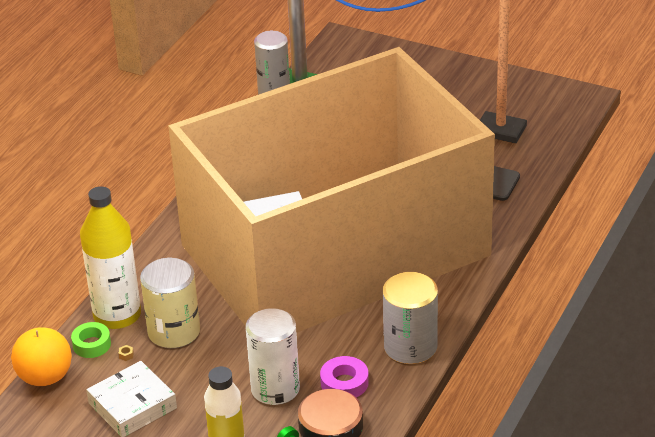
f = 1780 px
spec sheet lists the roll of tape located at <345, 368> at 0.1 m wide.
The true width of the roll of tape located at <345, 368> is 0.1 m.
